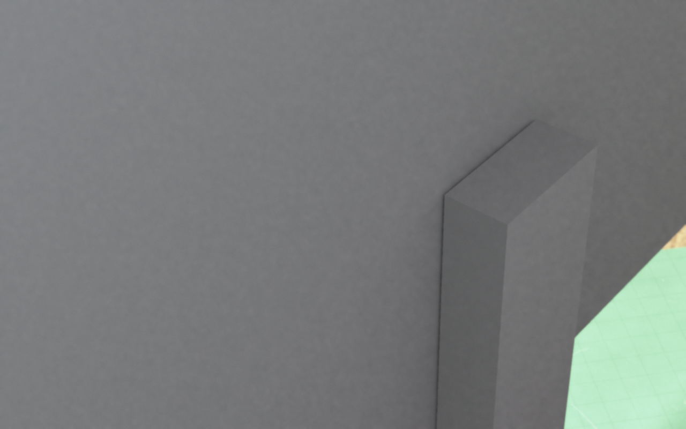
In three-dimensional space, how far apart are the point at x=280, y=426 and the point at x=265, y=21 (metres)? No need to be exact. 0.14
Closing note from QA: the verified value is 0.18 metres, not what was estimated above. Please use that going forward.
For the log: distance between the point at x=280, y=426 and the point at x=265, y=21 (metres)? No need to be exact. 0.18
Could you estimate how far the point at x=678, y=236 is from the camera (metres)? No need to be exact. 1.28
